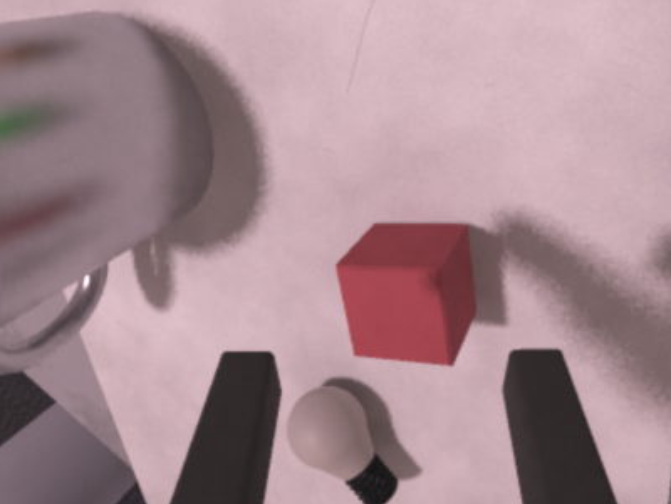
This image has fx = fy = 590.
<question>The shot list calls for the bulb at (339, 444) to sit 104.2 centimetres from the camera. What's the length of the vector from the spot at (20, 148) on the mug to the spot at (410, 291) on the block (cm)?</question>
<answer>Approx. 10.6 centimetres.</answer>
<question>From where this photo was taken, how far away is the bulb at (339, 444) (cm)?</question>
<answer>Approx. 21.9 centimetres.</answer>
